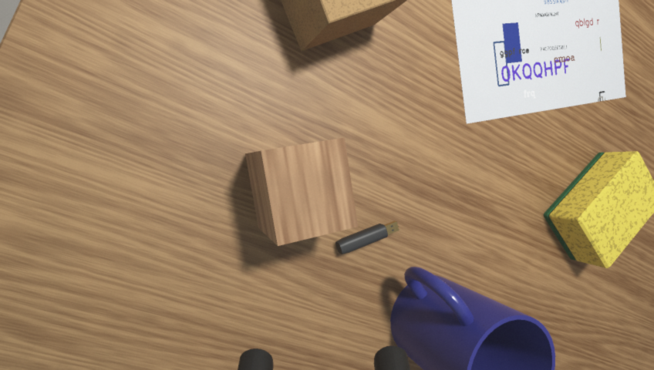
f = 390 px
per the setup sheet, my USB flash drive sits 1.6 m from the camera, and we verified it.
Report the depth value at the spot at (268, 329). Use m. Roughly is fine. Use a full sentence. Measured from the camera, the spot at (268, 329) is 0.3 m away.
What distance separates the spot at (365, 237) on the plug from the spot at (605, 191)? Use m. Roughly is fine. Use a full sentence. The straight-line distance between the spot at (365, 237) on the plug and the spot at (605, 191) is 0.24 m.
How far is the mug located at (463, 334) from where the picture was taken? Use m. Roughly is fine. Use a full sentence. The camera sees the mug located at (463, 334) at a depth of 0.26 m.
